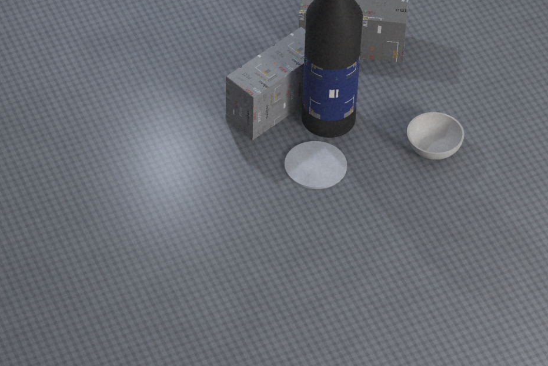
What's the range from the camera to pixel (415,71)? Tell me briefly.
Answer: The distance from the camera to pixel (415,71) is 368 cm.
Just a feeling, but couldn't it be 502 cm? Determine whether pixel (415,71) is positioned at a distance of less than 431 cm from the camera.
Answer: Yes
